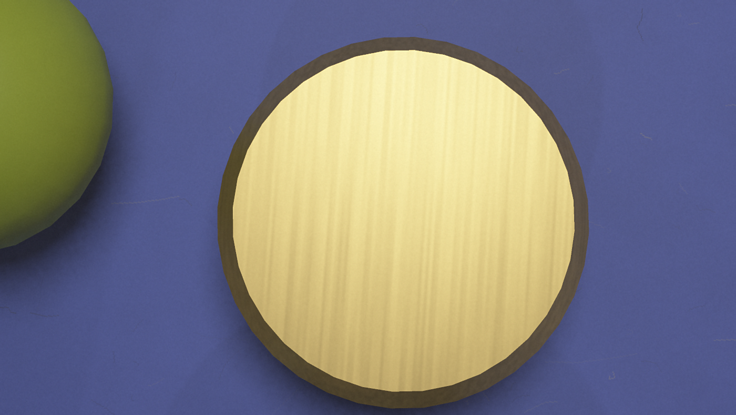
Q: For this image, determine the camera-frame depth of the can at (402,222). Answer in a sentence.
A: Along the camera's viewing axis, the can at (402,222) is 27.2 cm out.
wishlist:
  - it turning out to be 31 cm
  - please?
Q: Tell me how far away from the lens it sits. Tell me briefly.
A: The depth of the can at (402,222) is 27.2 cm.
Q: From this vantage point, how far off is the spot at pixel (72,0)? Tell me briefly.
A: The depth of the spot at pixel (72,0) is 31.2 cm.
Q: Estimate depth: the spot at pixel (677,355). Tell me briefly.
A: The depth at the spot at pixel (677,355) is 30.5 cm.
